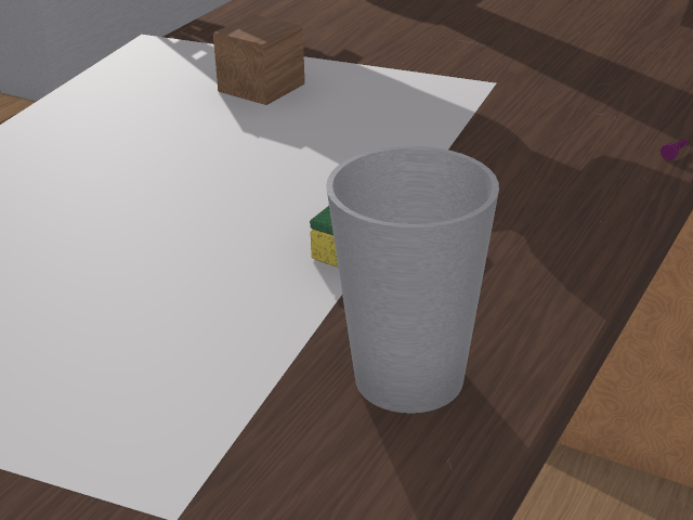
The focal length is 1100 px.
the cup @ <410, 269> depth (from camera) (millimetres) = 493
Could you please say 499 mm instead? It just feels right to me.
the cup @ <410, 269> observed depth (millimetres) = 493
